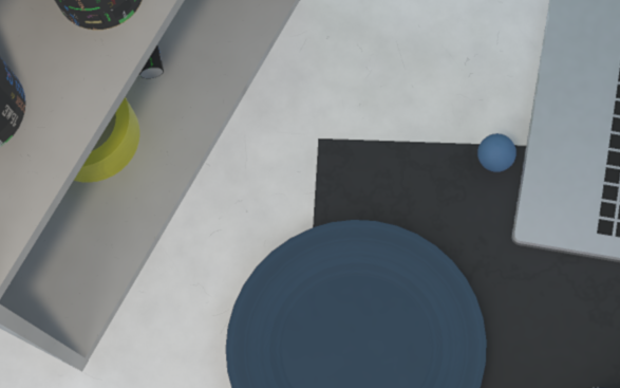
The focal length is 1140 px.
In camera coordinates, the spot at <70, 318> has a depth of 1175 mm.
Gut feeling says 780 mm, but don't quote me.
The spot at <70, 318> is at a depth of 1175 mm.
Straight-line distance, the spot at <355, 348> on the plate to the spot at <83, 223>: 310 mm.
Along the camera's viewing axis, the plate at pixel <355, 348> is 1148 mm out.
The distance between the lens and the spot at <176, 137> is 1227 mm.
